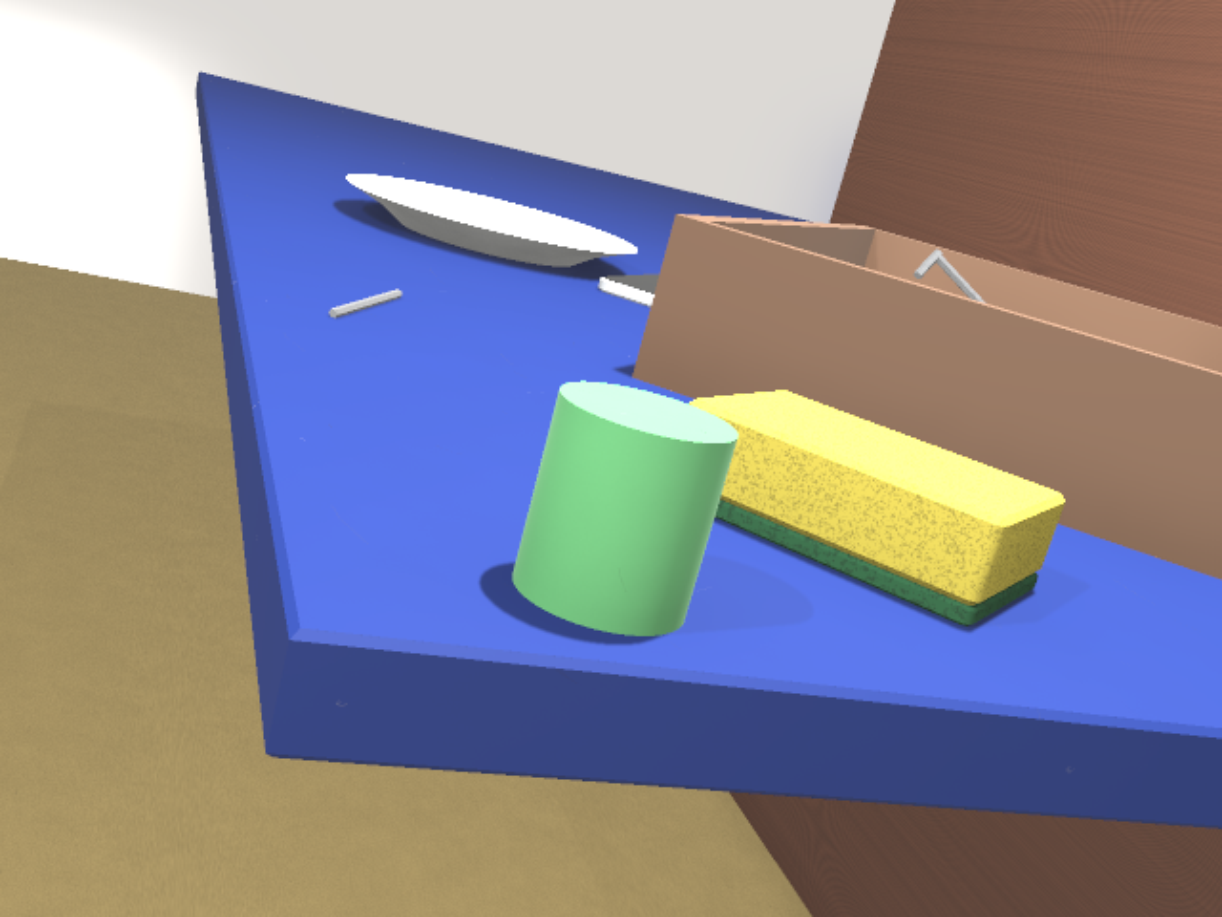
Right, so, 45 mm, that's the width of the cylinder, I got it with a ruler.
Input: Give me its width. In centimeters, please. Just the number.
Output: 4.5
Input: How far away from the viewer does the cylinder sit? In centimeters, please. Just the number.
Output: 32.9
